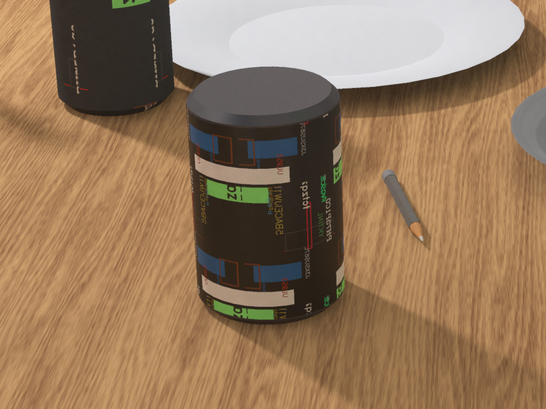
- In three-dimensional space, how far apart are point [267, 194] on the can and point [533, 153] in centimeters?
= 21.5
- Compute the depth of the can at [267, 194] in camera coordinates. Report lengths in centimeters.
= 86.2
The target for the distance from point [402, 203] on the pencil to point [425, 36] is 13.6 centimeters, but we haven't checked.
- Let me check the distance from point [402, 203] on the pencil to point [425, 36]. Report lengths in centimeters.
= 28.7
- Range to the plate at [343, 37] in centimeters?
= 126.8
